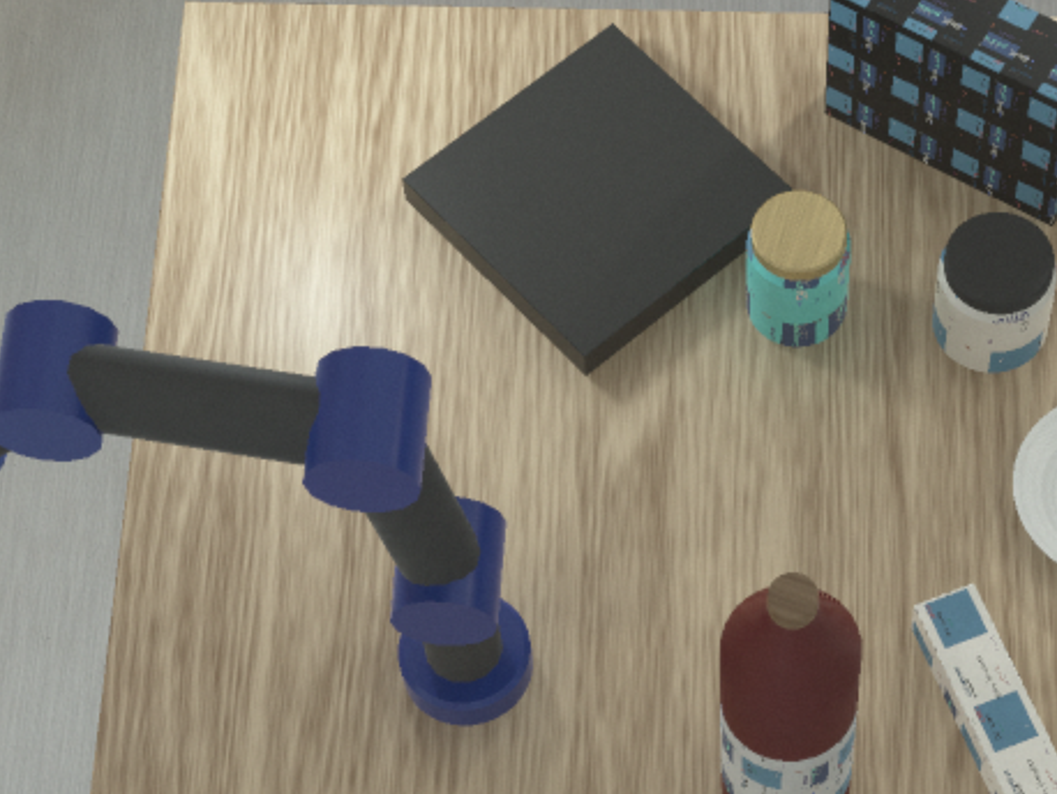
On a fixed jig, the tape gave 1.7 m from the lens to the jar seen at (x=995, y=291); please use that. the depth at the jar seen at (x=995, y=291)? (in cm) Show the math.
Depth: about 170.0 cm (from the question)
No estimate is needed, so the answer is 170.0 cm.
